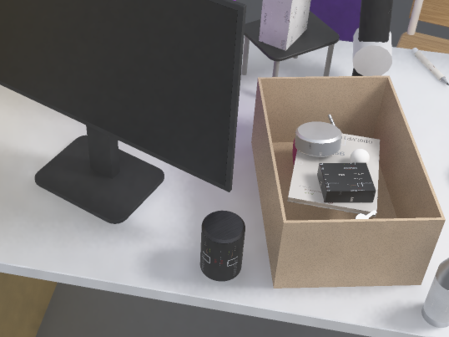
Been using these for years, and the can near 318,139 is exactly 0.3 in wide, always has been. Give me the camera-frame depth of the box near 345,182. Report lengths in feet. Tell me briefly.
The camera is 4.2 ft from the box near 345,182.
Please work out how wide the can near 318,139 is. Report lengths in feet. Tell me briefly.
0.3 in can't be right. It looks like about 0.3 ft.
